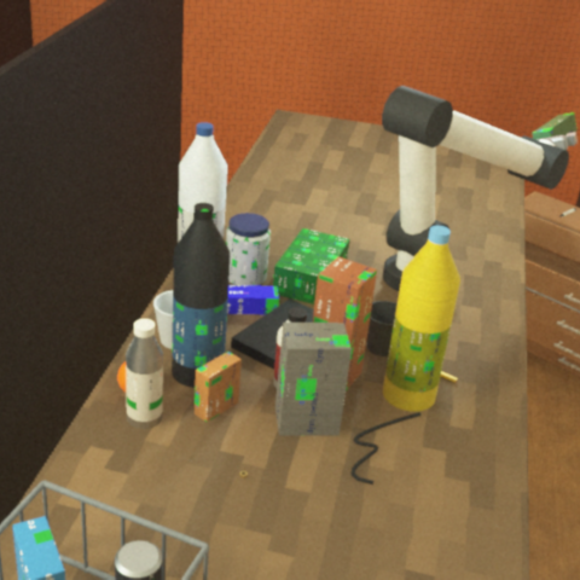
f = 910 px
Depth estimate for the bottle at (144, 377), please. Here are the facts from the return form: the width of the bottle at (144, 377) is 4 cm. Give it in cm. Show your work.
Actual size ≈ 4.0 cm (from the question)
Endpoints: (126, 373), (162, 373)
Size in the image = 162 - 126 = 36 px
Depth = focal length * actual size / size in the image = 910 * 4.0 / 36 = 101.1 cm
